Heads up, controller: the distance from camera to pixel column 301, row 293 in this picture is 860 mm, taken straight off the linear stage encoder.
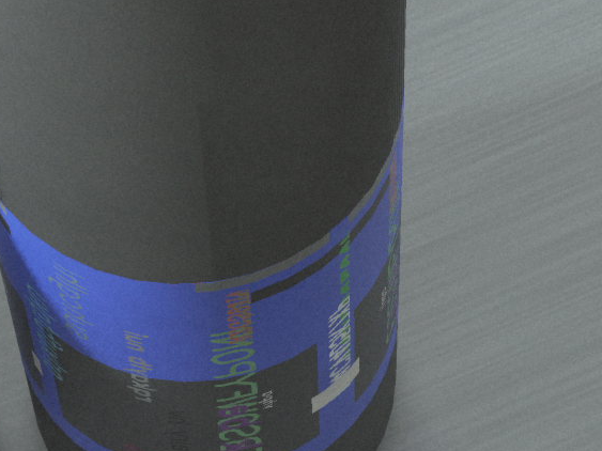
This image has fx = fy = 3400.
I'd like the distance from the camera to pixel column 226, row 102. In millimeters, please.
747
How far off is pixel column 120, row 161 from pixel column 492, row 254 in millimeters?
296
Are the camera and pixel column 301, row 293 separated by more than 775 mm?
Yes
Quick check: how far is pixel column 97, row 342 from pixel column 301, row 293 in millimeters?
59
